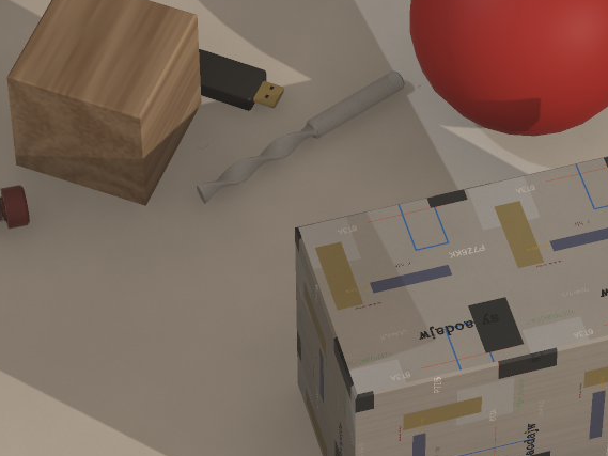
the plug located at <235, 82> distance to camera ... 48.4 inches
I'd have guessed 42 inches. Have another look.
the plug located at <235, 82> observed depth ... 48.4 inches
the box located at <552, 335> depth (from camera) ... 42.6 inches
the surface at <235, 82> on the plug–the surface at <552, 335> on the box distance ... 7.3 inches
